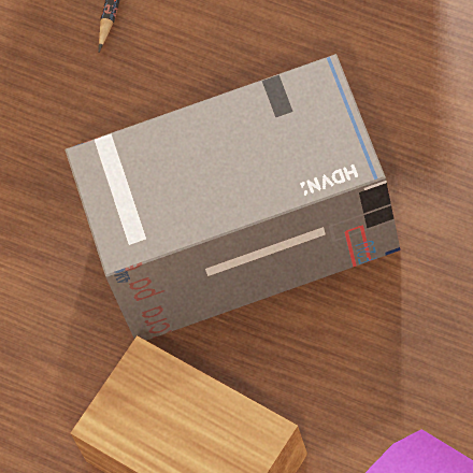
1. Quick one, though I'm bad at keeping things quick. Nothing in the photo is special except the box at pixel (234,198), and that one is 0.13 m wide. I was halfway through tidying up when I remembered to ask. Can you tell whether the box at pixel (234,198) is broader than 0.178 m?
nope
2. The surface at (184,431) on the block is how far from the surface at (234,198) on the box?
0.105 m
